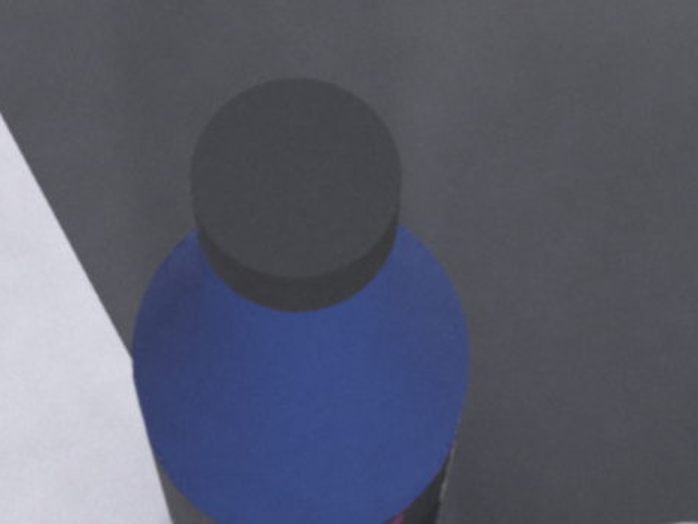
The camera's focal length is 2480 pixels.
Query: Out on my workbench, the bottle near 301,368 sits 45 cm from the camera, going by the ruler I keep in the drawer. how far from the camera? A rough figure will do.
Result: 45 cm.
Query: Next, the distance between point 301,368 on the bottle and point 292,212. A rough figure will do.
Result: About 5 cm.
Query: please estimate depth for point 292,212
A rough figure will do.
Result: About 40 cm.
